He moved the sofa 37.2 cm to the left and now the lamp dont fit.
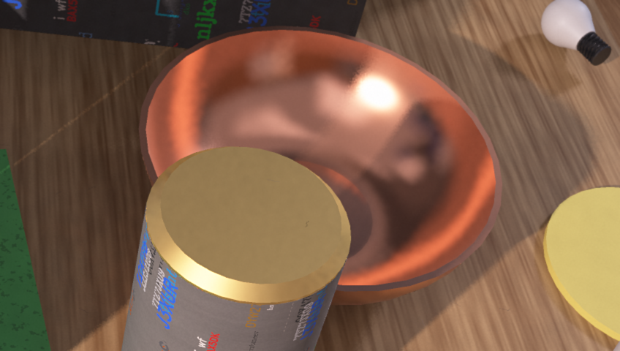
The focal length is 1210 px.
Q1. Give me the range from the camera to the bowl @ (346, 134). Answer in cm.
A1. 58.3cm.

